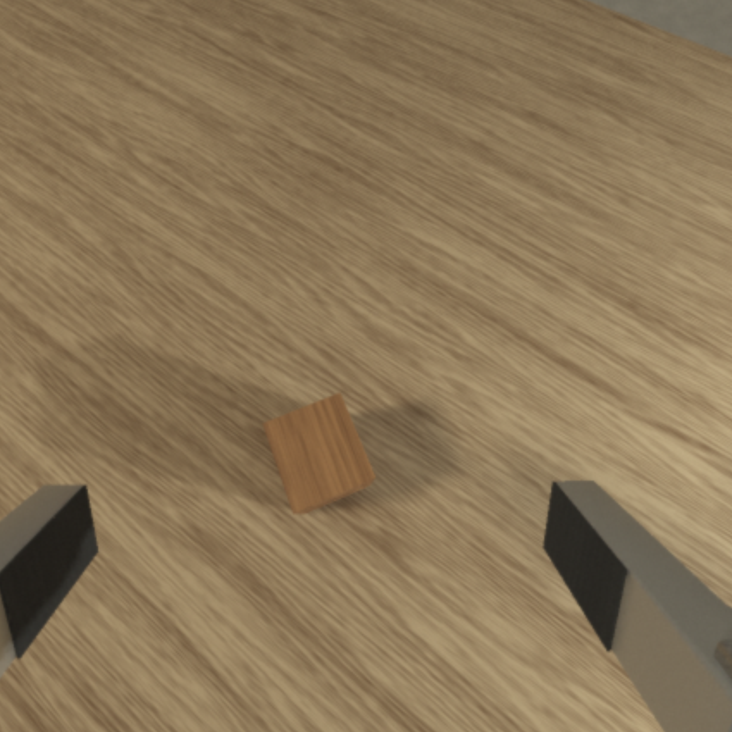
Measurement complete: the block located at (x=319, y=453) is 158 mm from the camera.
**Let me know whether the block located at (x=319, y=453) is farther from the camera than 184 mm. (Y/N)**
N.

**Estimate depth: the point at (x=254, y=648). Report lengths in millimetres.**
176 mm.

